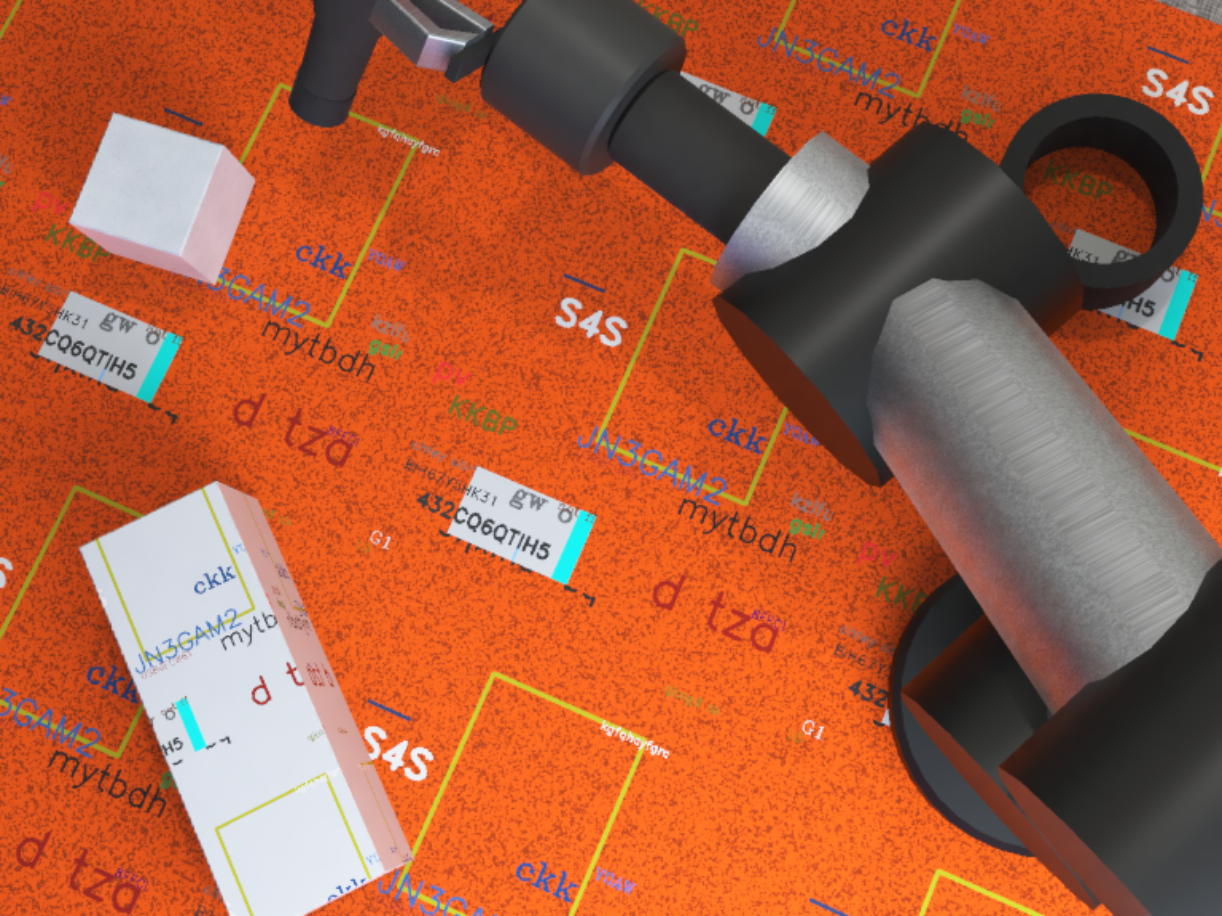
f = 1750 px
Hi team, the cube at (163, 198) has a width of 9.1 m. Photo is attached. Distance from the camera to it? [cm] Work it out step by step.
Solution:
9.1 m can't be right, so I'll go by the picture.
Physical span ≈ 7.7 cm
Edges: (90, 169), (236, 225)
Span in pixels = √((236 − 90)² + (225 − 169)²) = 156 px
Depth = focal length × physical span / span in pixels = 1750 × 7.7 / 156 = 86.4 cm
